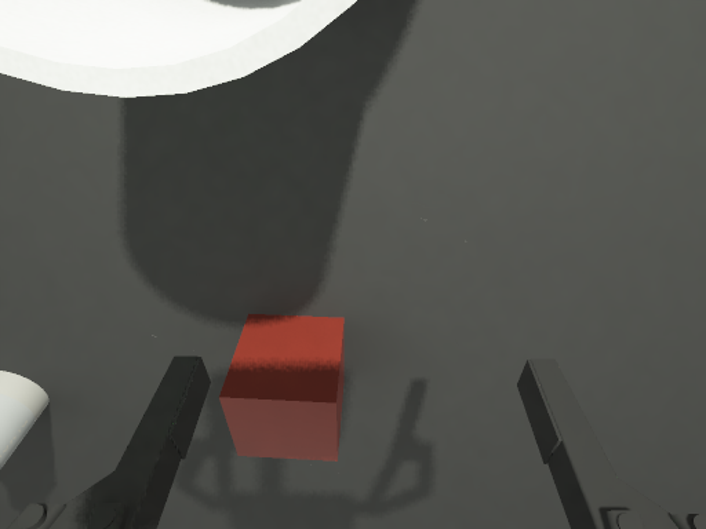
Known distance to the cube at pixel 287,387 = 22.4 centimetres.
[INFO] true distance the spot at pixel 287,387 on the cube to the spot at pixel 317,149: 12.9 centimetres
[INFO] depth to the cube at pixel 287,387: 22.4 centimetres
